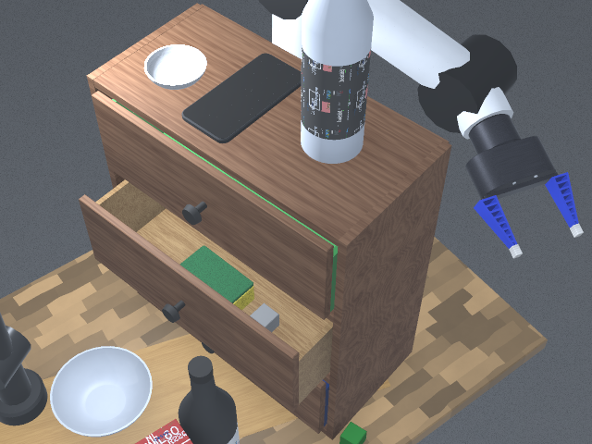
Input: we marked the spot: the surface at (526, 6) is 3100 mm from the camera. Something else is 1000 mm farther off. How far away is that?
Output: 4100 mm
